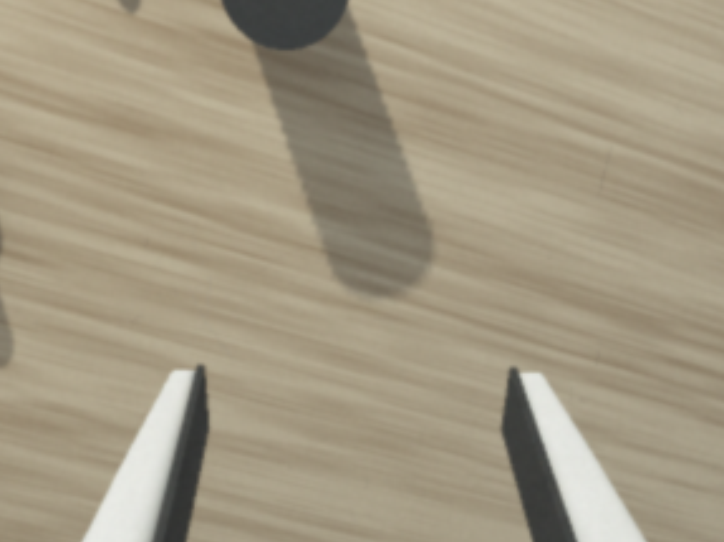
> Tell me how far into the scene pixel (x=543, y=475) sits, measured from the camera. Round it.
~10 centimetres
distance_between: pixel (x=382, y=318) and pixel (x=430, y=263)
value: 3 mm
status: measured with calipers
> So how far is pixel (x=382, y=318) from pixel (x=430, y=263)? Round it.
Roughly 3 centimetres. The 3 mm figure must have the wrong number or unit.
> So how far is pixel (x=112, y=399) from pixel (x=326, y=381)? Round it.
~9 centimetres
